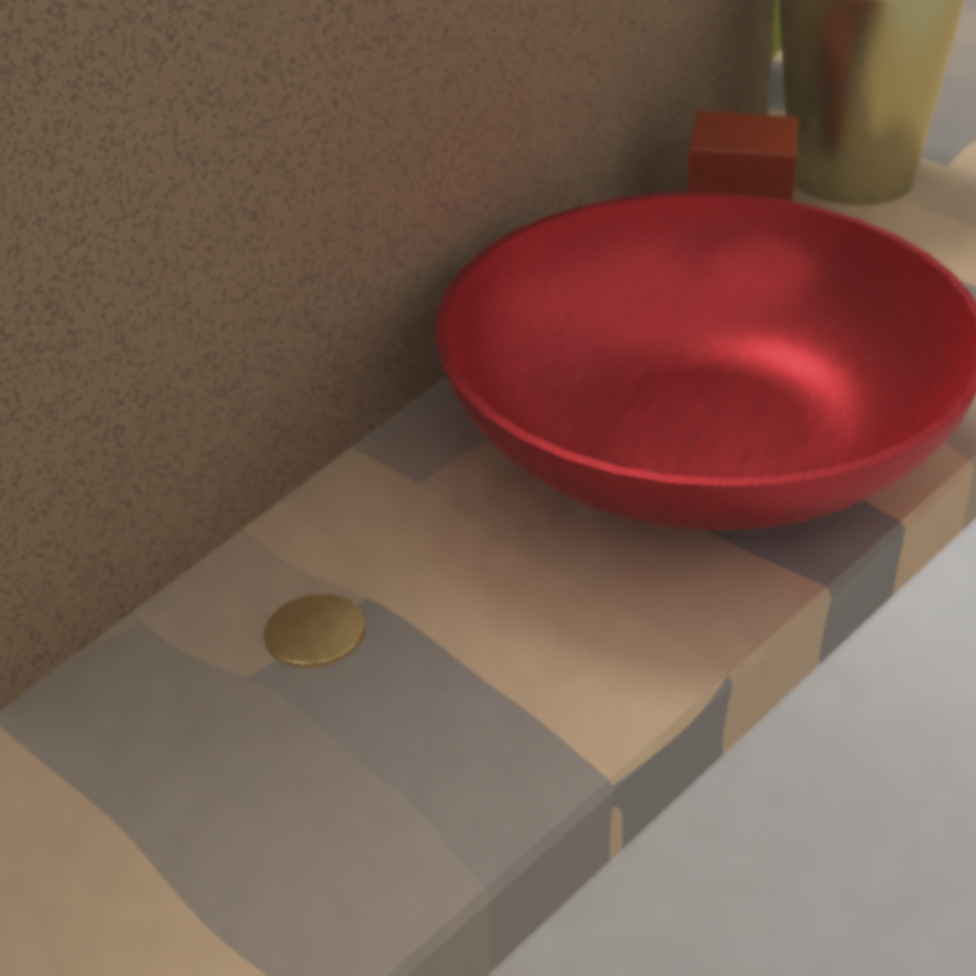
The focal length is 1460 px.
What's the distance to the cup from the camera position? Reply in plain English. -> Measured from the camera, the cup is 535 millimetres away.
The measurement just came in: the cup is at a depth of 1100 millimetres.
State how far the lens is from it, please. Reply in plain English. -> The distance from the camera to the cup is 1100 millimetres.
